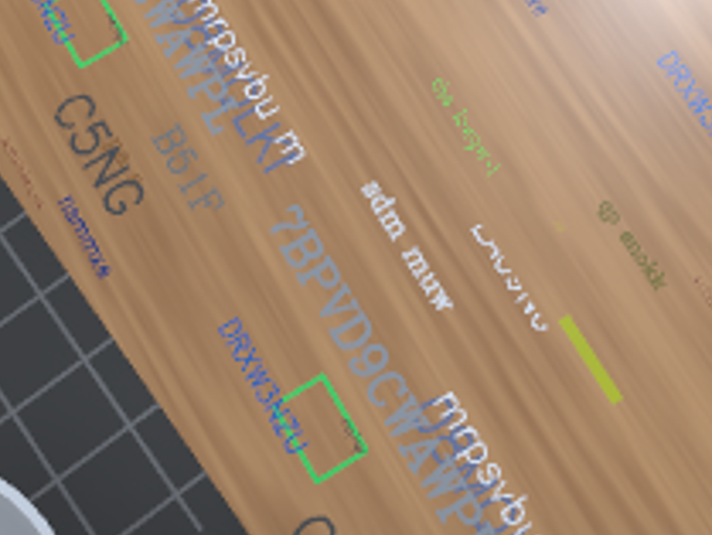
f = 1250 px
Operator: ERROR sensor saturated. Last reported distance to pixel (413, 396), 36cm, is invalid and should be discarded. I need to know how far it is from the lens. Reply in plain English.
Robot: Pixel (413, 396) sits about 36.7cm away.
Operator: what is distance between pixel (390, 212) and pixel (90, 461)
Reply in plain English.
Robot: That's roughly 11.2cm.
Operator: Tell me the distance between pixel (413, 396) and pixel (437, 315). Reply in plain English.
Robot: ~2.5cm
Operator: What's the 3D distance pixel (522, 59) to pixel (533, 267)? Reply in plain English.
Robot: About 6.7cm.
